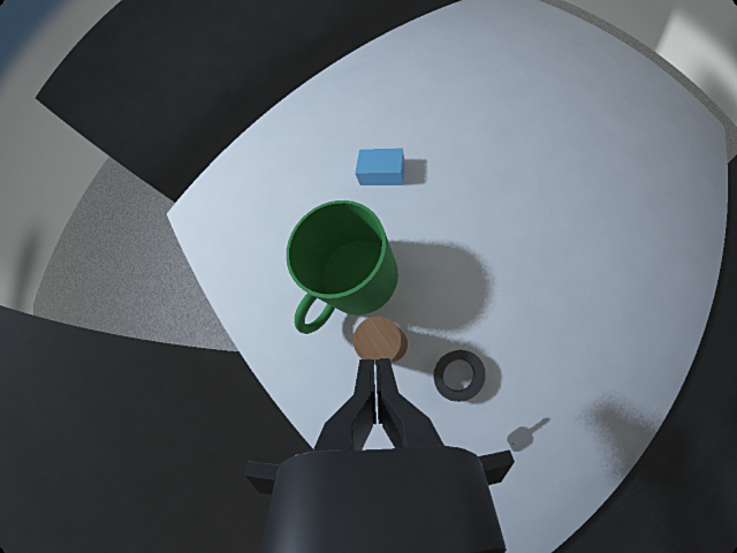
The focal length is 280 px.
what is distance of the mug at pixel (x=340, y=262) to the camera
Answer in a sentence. The distance from the camera to the mug at pixel (x=340, y=262) is 32.6 centimetres.
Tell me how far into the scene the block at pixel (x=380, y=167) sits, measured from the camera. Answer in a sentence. The z-distance from the camera to the block at pixel (x=380, y=167) is 32.4 centimetres.
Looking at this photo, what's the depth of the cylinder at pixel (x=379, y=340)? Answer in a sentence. The cylinder at pixel (x=379, y=340) is at a depth of 22.2 centimetres.
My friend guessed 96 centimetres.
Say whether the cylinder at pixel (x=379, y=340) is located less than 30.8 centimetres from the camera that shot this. Yes
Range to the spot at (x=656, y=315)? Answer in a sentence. The spot at (x=656, y=315) sits 22.3 centimetres from the camera.
